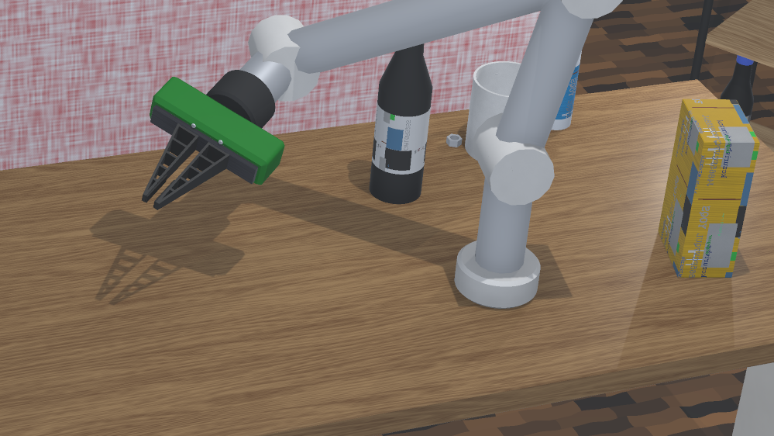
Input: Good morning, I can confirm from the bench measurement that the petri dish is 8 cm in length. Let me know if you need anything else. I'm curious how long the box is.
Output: Approx. 20 cm
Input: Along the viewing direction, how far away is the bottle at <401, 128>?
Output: Approx. 222 cm
